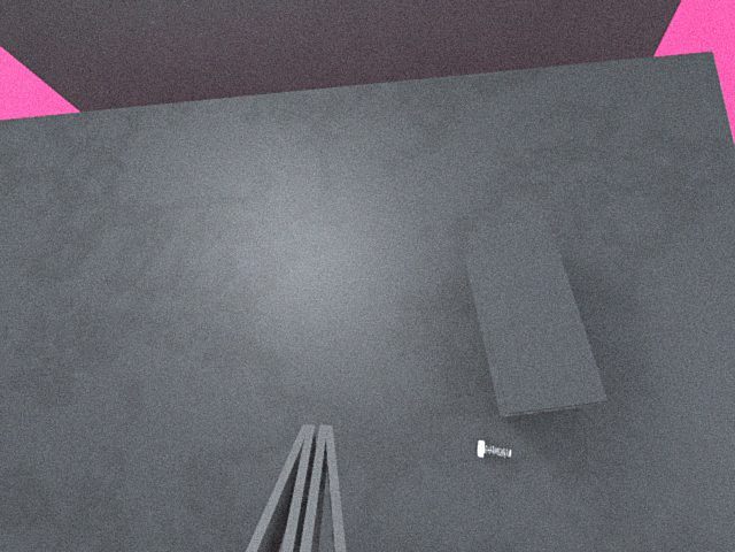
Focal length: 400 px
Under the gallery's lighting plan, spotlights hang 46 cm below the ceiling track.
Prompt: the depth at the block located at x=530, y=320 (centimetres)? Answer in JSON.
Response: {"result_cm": 27.6}

